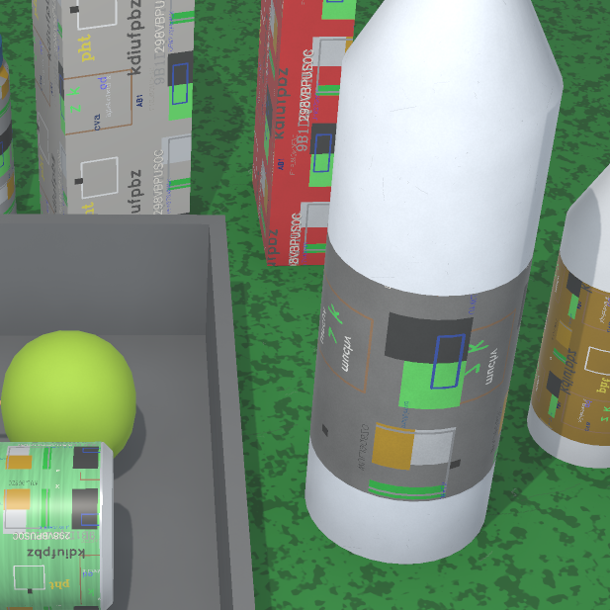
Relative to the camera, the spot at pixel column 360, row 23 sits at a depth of 120cm.
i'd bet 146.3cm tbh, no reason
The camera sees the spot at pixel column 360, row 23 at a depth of 120cm.
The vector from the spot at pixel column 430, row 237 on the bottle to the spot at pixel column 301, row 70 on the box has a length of 24.3cm.
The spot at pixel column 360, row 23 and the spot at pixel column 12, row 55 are 24.8cm apart.
